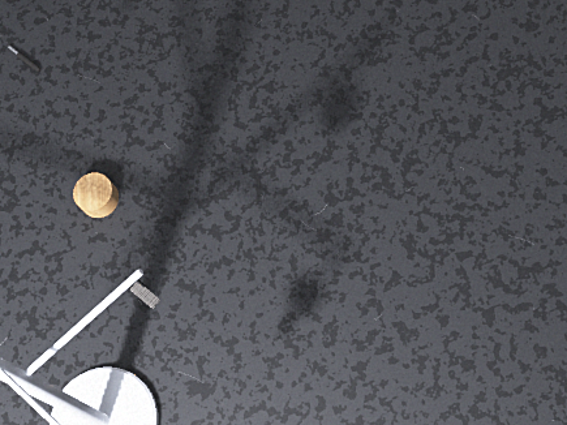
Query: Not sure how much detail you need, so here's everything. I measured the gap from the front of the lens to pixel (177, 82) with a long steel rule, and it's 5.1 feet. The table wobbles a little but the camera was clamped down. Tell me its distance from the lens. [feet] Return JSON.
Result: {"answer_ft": 5.1}
